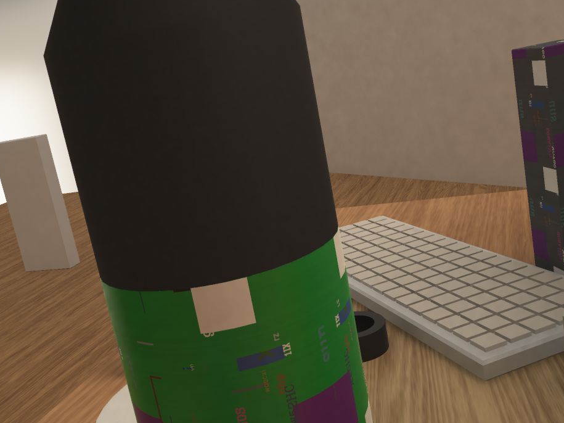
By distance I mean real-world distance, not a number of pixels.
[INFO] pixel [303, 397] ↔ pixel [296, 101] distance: 9.5 centimeters
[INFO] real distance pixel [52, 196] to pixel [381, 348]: 313.9 centimeters
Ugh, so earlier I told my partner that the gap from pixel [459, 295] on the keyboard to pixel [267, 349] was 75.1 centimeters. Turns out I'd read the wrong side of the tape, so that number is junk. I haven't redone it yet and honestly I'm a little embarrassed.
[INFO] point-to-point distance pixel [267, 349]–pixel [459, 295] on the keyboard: 33.4 centimeters
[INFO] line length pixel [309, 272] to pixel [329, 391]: 4.2 centimeters
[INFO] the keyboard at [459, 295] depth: 51.7 centimeters
